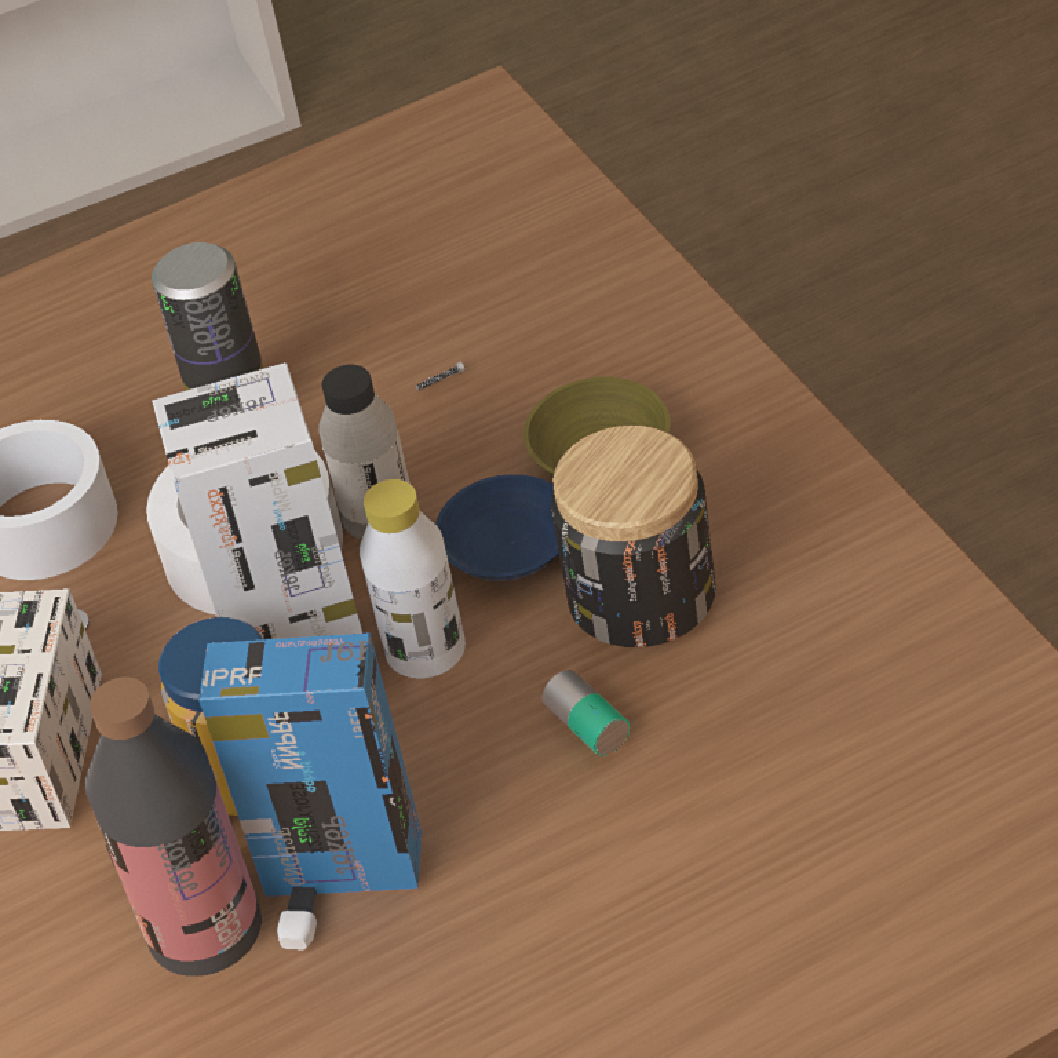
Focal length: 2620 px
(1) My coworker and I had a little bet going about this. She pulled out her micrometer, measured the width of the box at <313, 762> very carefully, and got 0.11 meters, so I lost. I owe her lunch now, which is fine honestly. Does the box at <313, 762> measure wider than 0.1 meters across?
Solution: Yes.
